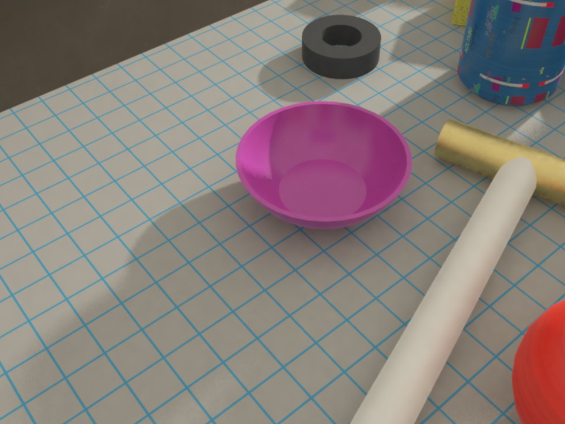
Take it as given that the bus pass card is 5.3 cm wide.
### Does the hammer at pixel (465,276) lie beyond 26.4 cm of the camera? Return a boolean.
true

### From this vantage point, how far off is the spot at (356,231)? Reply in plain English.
Depth: 39.5 cm.

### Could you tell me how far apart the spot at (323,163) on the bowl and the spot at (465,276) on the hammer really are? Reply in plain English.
~13.2 cm

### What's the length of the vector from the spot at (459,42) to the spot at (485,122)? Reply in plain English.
I get 10.2 cm.

